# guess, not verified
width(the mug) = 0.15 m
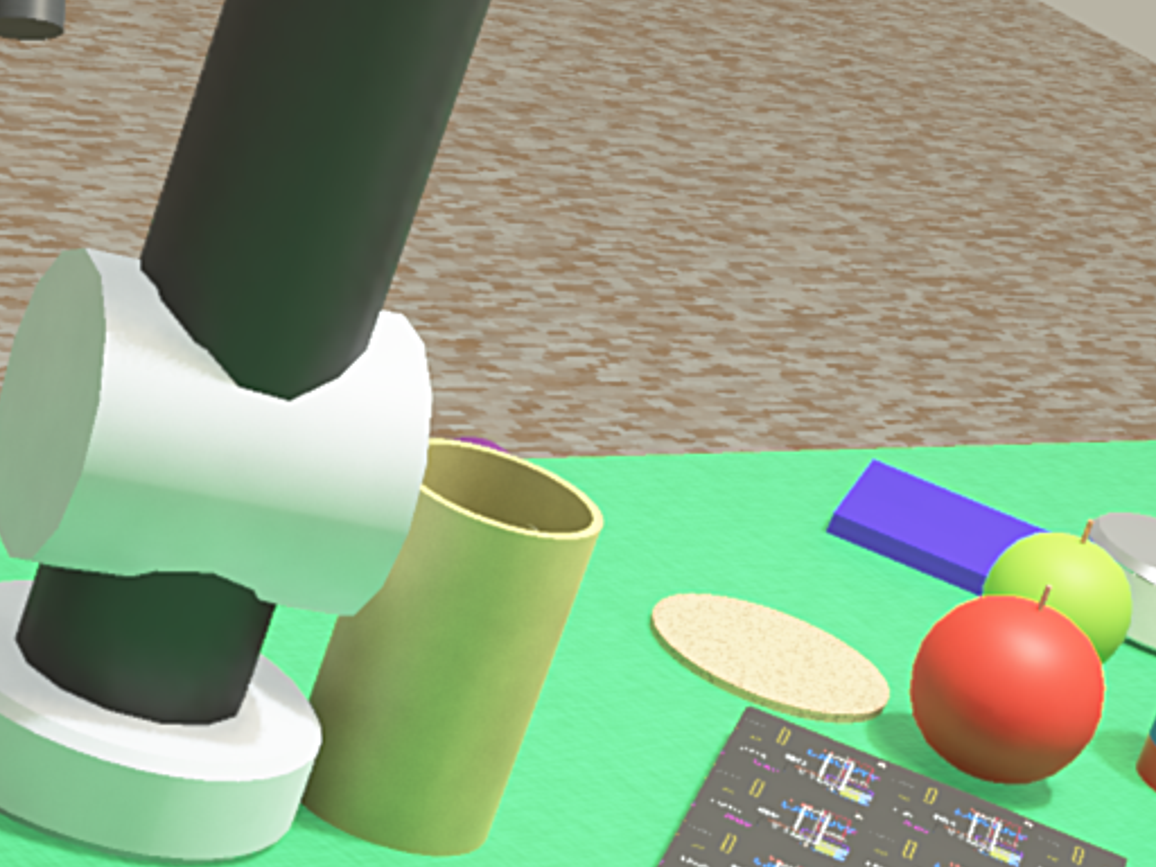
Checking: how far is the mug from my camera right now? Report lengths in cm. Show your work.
True size ≈ 6.5 cm
Edges: (345, 614), (540, 685)
Size in pixels = √((540 − 345)² + (685 − 614)²) = 208 px
Focal length ≈ 4330 px
Distance = focal length × true size / size in pixels = 4330 × 6.5 / 208 = 135.3 cm
